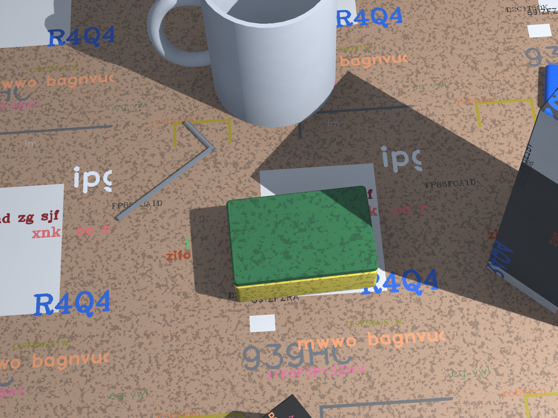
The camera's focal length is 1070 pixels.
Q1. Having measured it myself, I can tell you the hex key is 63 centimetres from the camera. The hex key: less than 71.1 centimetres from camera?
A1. Yep.

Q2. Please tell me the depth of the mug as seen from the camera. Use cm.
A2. Depth: 57.9 centimetres.

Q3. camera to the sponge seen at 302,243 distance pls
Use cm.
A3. The depth is 57.9 centimetres.

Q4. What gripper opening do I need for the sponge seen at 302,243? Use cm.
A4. 7.8 centimetres wide.

